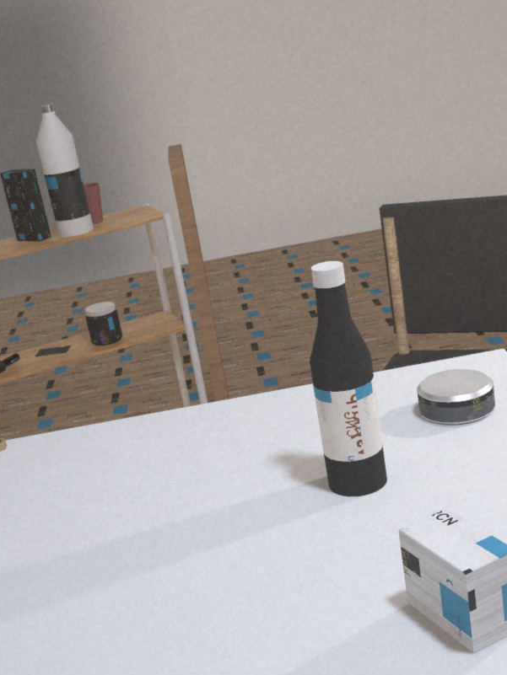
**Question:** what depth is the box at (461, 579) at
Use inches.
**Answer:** 28.1 inches

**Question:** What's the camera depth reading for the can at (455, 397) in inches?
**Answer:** 42.5 inches

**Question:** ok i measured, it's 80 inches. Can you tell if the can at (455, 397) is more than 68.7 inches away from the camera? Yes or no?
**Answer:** yes

